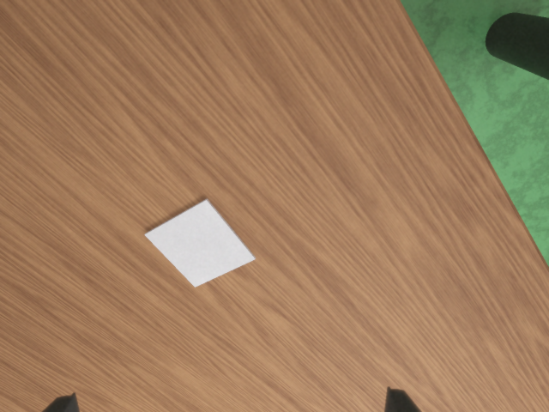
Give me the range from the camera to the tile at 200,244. 26.9 centimetres, roughly.
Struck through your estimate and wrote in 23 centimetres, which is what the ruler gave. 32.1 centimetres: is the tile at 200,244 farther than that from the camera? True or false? False
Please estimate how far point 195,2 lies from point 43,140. Straight line: 11.4 centimetres.
